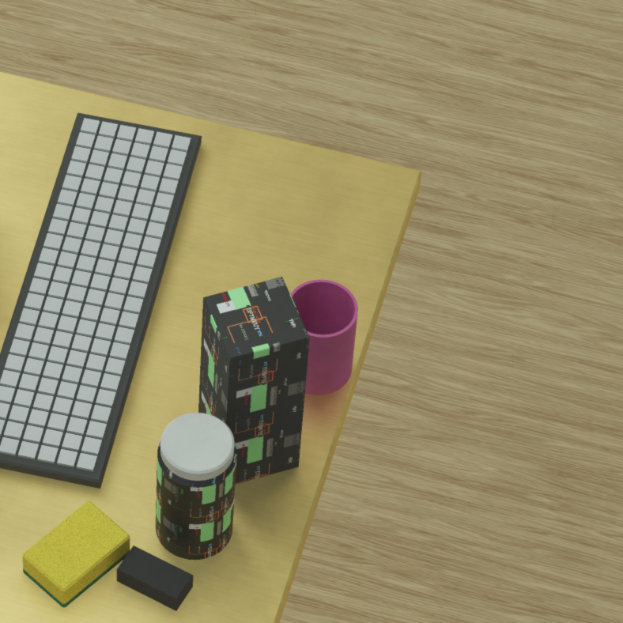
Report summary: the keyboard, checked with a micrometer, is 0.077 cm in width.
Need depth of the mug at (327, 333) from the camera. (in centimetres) Roughly 331 cm
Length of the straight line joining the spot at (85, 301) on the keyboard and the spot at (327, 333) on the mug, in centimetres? Roughly 24 cm
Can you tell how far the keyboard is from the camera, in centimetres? Roughly 333 cm
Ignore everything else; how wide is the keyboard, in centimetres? It looks closer to 13 cm, so I'd double-check that 0.077 cm.
